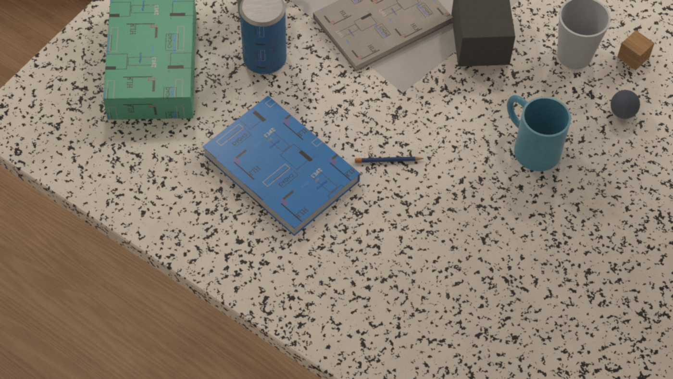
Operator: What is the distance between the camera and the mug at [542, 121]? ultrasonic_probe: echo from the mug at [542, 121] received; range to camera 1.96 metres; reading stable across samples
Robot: 1.96 metres
